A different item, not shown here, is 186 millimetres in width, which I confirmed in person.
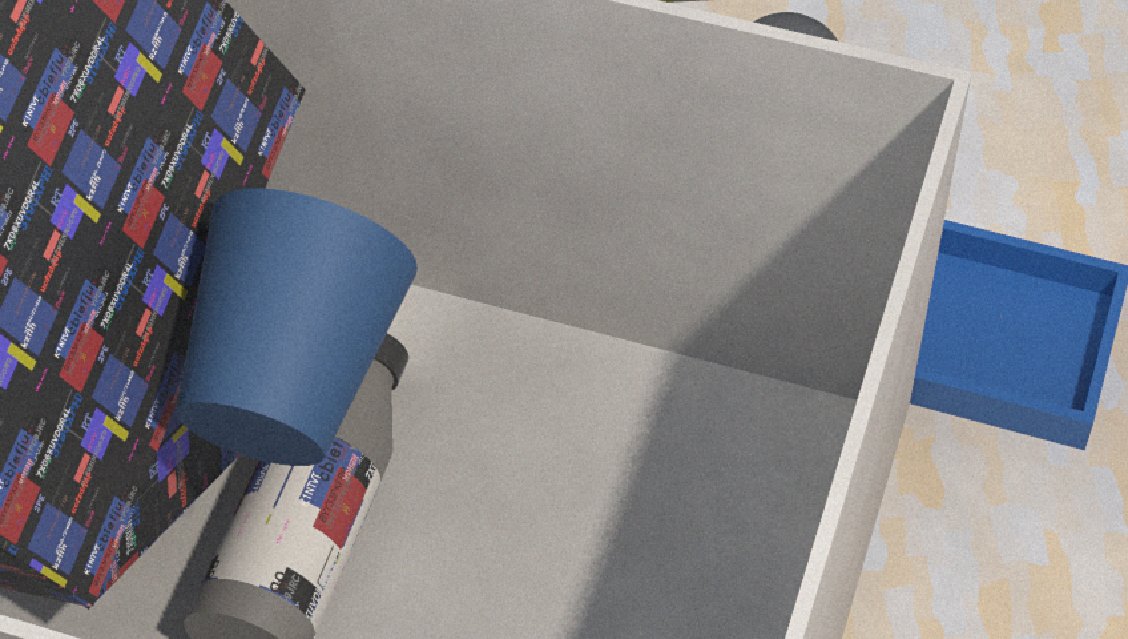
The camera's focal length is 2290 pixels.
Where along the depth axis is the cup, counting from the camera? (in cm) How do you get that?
Real span ≈ 6.4 cm
Edge pixels: (197, 299), (373, 357)
Span in the image = √((373 − 197)² + (357 − 299)²) = 185 px
Depth = focal length × real span ÷ span in the image = 2290 × 6.4 ÷ 185 = 79.2 cm
